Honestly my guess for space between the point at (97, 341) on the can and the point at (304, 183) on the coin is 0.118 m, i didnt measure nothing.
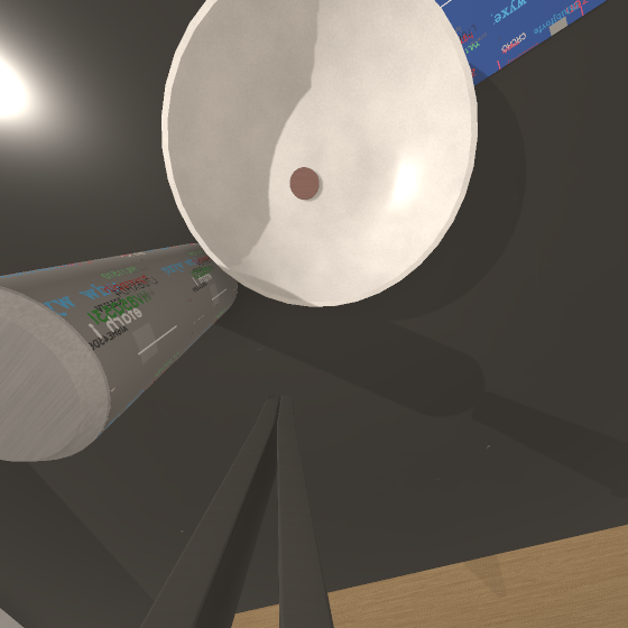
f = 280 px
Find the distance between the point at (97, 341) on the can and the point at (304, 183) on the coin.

about 0.14 m

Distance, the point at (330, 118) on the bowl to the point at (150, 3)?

about 0.111 m

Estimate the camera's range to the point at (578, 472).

about 0.247 m

